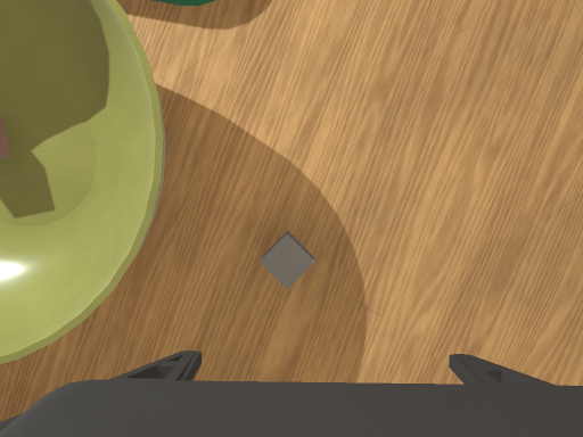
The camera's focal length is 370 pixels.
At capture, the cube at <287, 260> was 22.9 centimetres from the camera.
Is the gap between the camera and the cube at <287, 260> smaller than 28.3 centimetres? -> yes
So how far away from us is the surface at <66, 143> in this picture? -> about 24.5 centimetres
